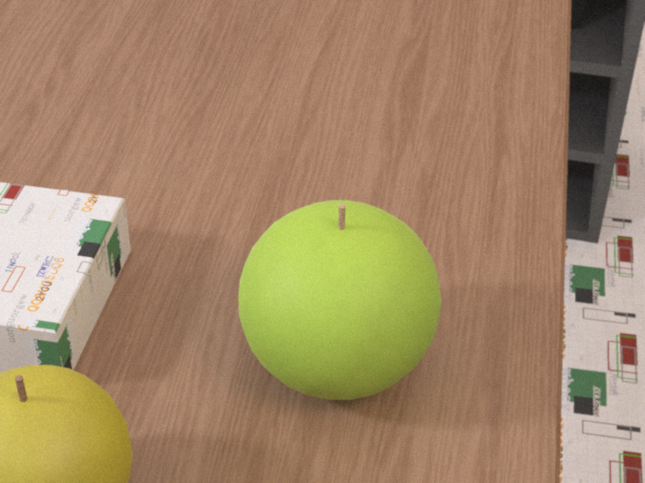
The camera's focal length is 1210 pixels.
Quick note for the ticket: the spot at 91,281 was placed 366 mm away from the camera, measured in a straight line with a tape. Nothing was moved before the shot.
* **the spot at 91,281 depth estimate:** 366 mm
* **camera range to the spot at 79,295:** 357 mm
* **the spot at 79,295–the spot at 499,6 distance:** 259 mm
